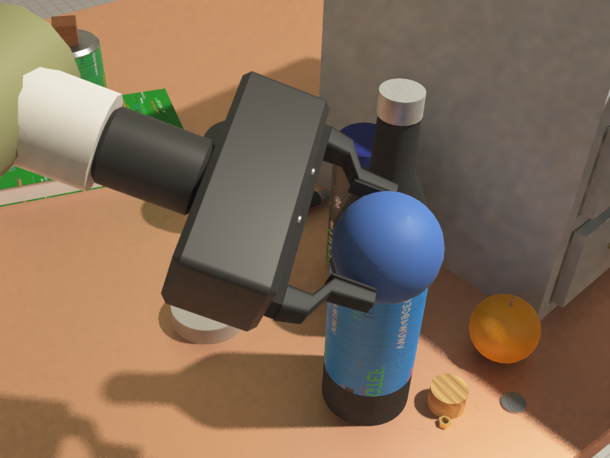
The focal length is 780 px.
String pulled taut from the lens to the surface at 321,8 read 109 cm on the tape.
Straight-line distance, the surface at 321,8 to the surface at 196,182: 78.9 cm.
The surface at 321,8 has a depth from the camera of 109 cm.
